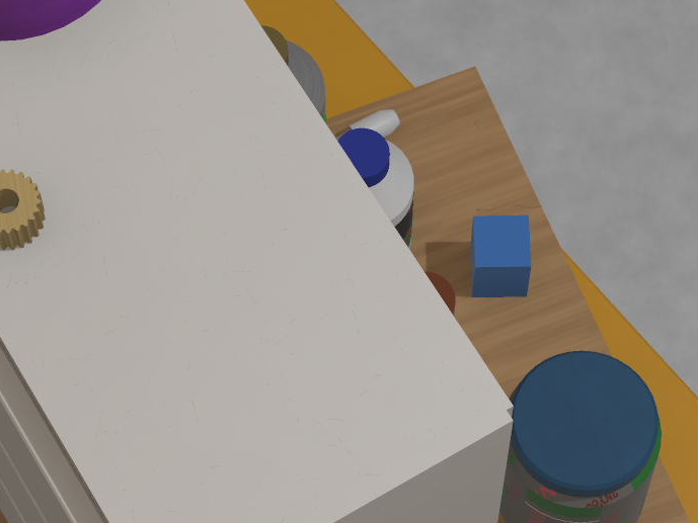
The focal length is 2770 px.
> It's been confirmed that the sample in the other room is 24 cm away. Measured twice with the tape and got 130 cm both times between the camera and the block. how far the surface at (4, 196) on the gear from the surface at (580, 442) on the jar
33.6 cm
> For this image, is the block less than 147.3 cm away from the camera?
yes
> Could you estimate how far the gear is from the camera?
97.2 cm
